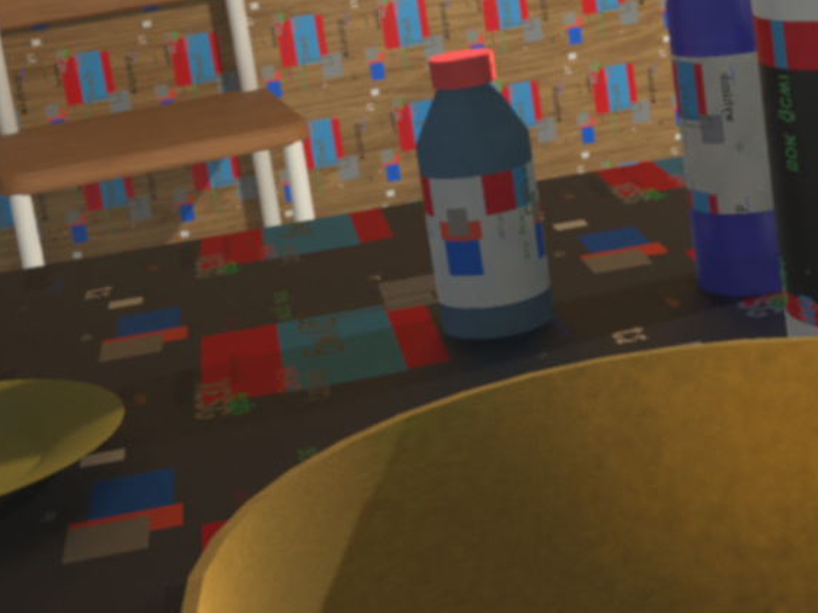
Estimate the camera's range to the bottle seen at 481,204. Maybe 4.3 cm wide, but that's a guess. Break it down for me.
Actual span: about 5.2 cm
Edges: (424, 201), (535, 185)
Span in the image = sqrt((535 - 424)^2 + (201 - 185)^2) = 112 px
Focal length: about 1830 px
Distance from the camera = focal length * actual span / span in the image = 1830 * 5.2 / 112 = 85.0 cm
